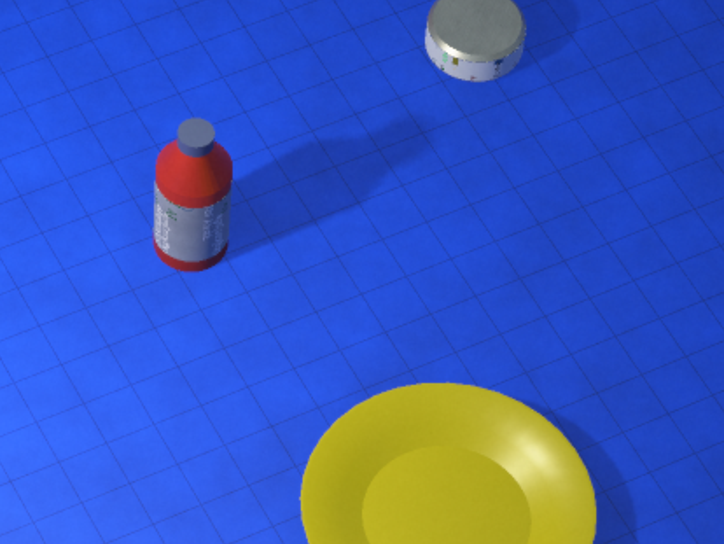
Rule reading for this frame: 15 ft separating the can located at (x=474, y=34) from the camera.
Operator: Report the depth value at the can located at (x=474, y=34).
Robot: 15 ft.
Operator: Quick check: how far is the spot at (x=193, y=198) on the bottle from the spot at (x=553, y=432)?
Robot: 1.5 ft.
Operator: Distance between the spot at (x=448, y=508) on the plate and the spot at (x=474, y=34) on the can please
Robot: 2.1 ft.
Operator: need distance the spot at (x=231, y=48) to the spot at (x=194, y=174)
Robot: 1.2 ft.
